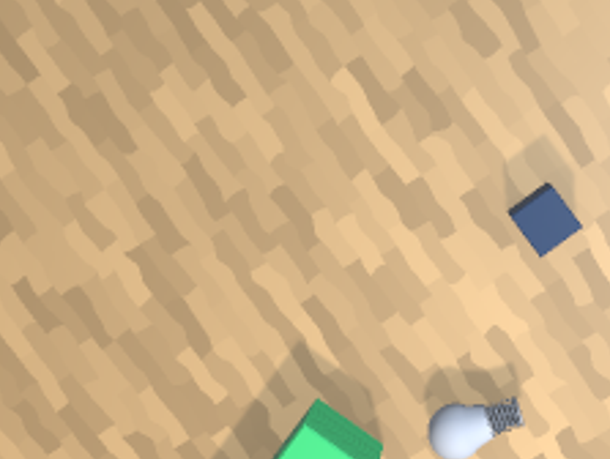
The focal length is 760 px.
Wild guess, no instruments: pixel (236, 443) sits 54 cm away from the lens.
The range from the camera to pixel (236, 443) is 43.1 cm.
